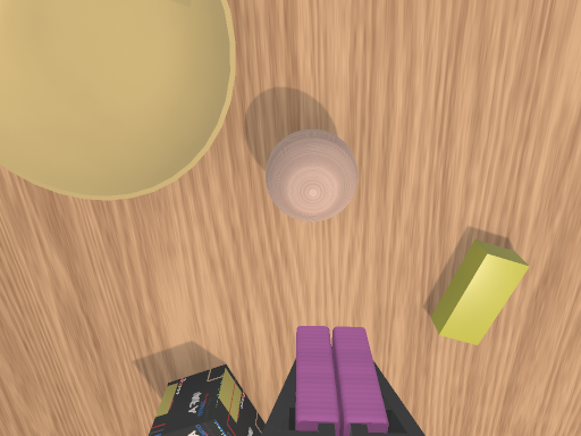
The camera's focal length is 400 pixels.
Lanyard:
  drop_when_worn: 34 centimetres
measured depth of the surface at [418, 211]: 29 centimetres
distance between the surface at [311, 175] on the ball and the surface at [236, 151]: 7 centimetres
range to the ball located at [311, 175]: 22 centimetres
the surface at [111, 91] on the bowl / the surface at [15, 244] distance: 15 centimetres
